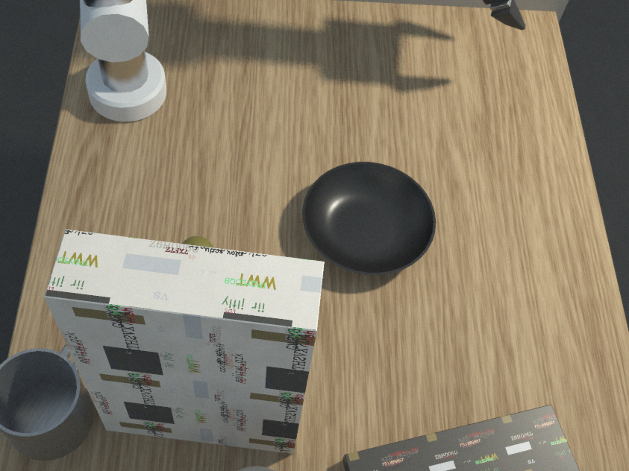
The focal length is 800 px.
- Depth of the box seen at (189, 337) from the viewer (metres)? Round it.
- 0.58 m
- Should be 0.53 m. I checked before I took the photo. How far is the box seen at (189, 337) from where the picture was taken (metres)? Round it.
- 0.53 m
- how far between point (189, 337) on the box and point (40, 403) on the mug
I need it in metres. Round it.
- 0.28 m
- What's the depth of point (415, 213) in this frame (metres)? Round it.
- 0.86 m
